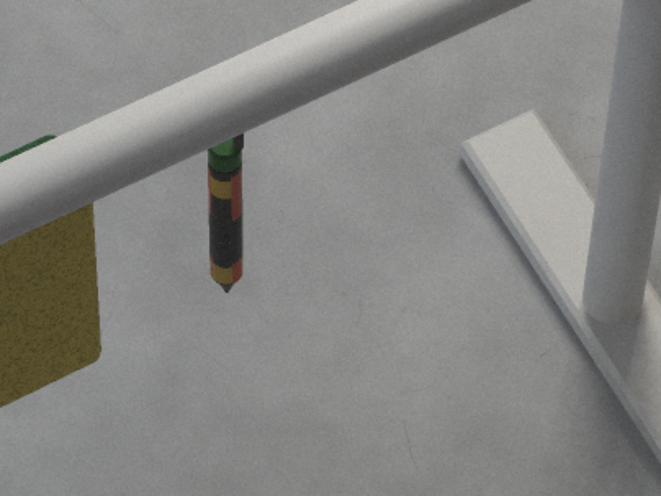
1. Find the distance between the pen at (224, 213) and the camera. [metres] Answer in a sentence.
It's roughly 1.26 m from the lens.
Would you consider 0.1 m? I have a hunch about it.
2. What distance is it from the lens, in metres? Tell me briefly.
1.26 m or so.
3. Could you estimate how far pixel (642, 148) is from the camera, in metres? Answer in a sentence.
The depth is 1.35 m.
